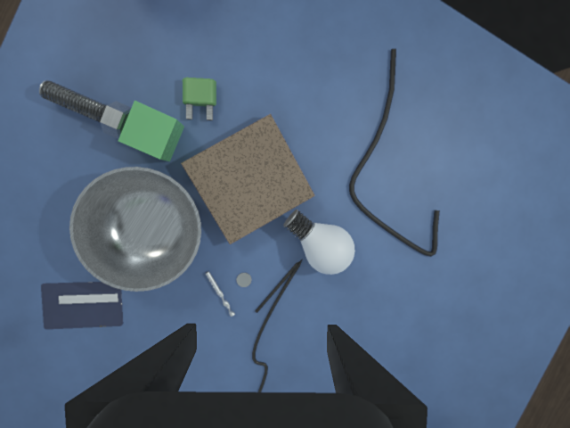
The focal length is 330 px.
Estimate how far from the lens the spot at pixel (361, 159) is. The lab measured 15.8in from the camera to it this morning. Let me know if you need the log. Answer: The depth of the spot at pixel (361, 159) is 15.8in.
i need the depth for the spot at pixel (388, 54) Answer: Relative to the camera, the spot at pixel (388, 54) sits at a depth of 15.5in.
